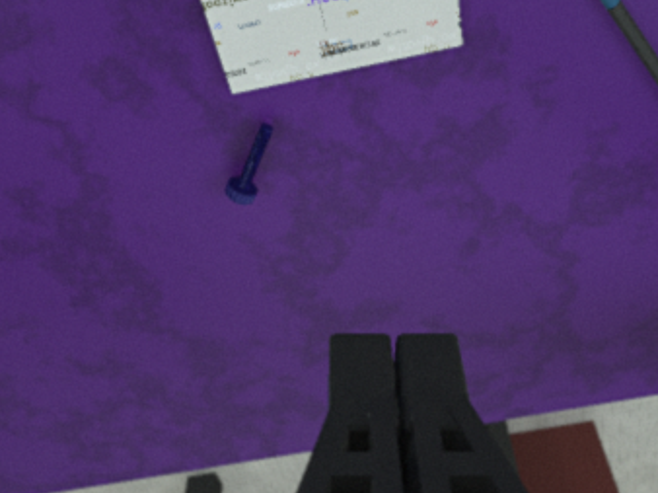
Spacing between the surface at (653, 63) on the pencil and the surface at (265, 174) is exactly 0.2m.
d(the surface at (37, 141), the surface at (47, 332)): 0.14m.
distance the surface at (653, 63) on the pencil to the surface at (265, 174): 0.2m.
